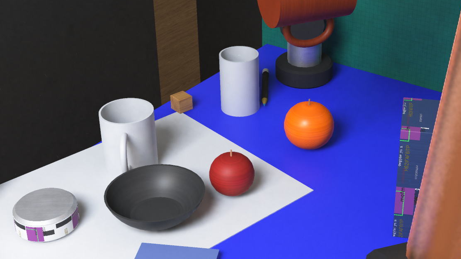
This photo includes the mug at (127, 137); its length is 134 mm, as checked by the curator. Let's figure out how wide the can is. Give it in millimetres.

Approx. 100 mm

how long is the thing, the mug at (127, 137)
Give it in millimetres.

134 mm

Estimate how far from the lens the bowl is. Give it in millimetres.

Approx. 1341 mm

